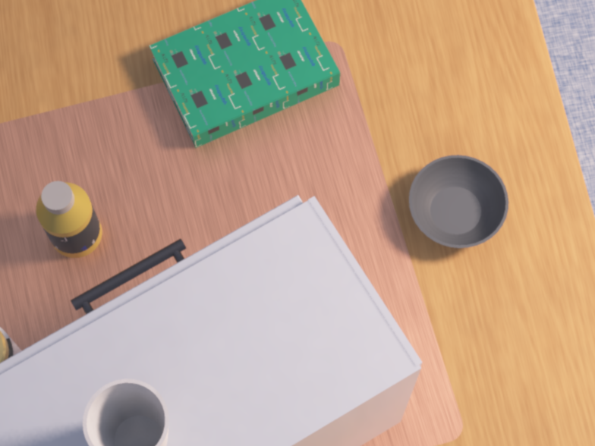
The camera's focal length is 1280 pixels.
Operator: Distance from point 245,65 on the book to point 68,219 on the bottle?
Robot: 26.5 cm
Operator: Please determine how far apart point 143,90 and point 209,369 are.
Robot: 44.5 cm
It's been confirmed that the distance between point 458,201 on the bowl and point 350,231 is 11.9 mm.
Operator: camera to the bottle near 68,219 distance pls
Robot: 125.4 cm
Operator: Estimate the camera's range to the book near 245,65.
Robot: 137.5 cm
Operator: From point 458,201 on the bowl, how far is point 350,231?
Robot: It looks closer to 11.9 cm, so I'd double-check that 11.9 mm.
